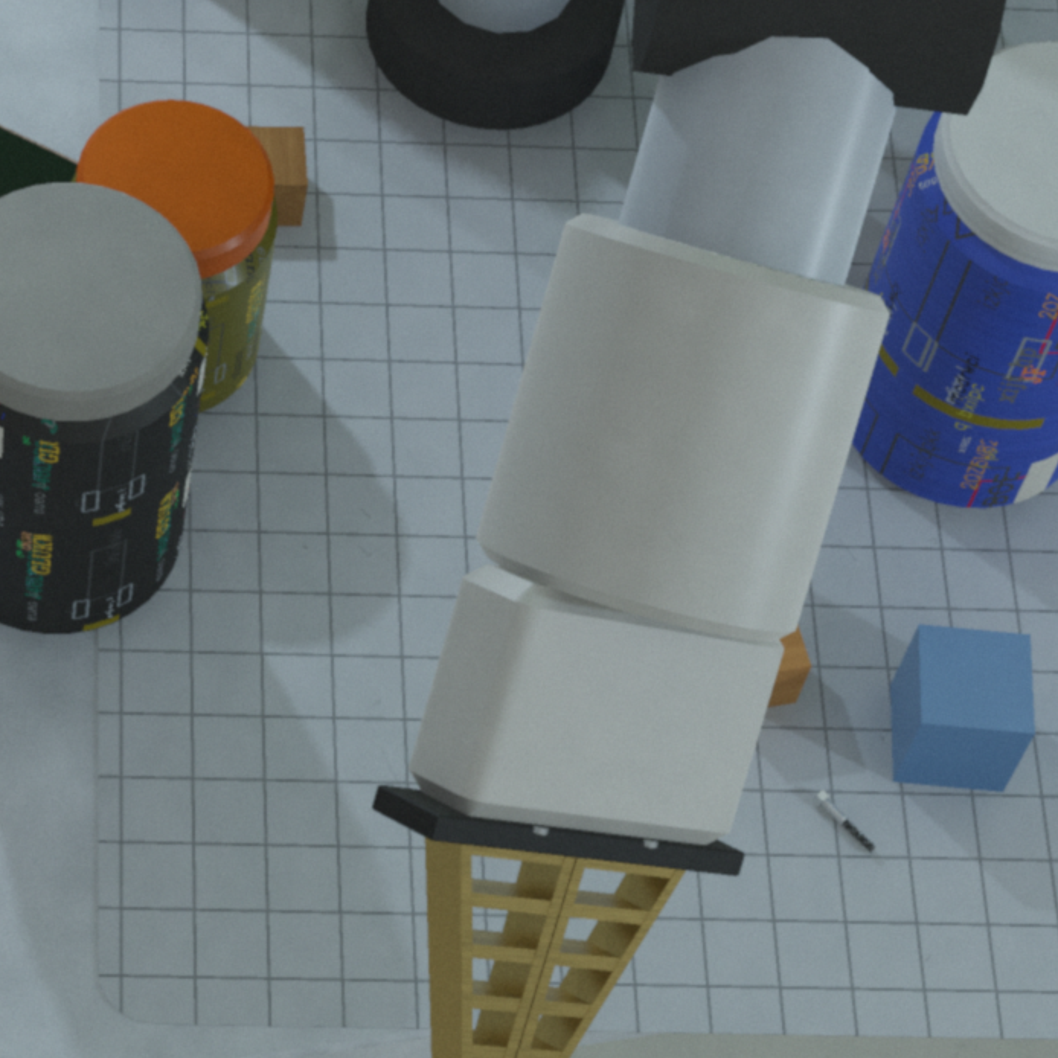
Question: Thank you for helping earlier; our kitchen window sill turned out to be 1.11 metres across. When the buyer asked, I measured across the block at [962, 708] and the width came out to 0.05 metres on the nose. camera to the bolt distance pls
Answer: 1.34 metres

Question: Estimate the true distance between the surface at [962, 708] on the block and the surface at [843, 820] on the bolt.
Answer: 0.06 metres

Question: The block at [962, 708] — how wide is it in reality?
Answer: 0.05 metres

